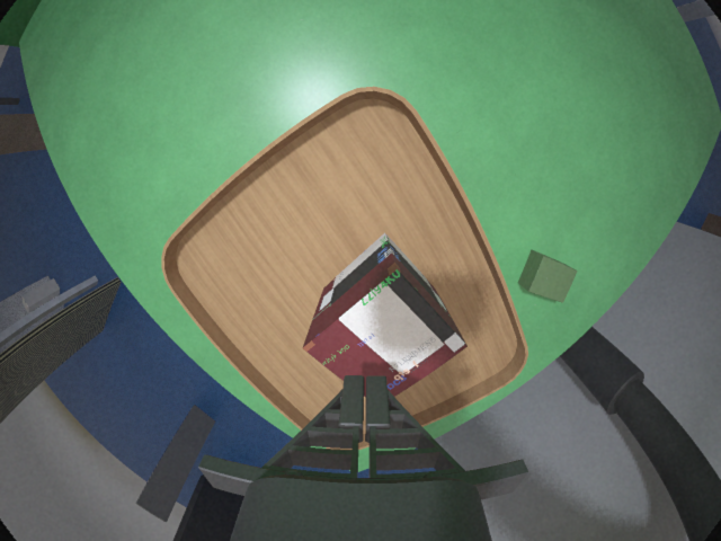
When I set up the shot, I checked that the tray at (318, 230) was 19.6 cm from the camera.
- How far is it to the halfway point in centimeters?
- 9.8 cm.
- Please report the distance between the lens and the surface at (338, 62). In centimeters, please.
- 15.6 cm.
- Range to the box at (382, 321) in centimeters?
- 12.8 cm.
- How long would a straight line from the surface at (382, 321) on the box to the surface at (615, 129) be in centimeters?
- 29 cm.
